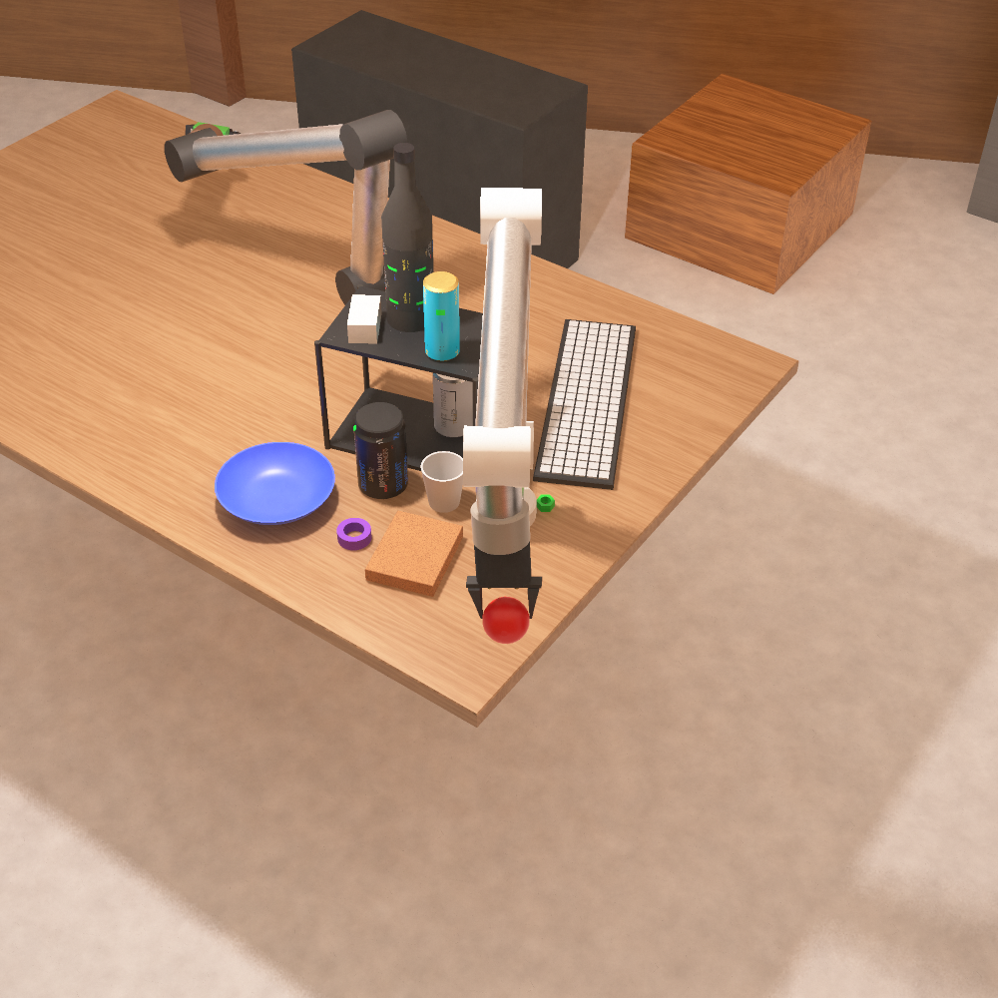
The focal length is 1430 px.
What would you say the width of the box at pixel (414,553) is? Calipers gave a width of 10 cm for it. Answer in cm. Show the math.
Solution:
Real span: about 10.0 cm (given)
So the width is 10.0 cm.
